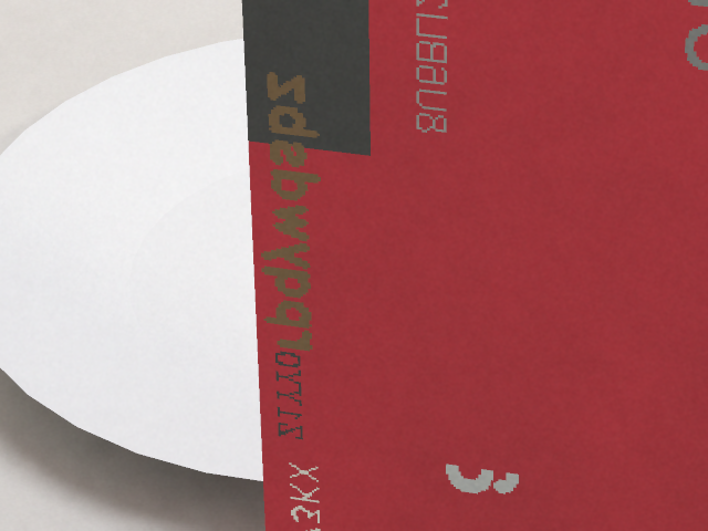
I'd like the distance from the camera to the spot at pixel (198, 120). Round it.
About 0.69 meters from the camera.
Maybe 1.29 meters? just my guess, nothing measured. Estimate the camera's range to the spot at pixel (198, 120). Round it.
Looks like 0.69 meters.
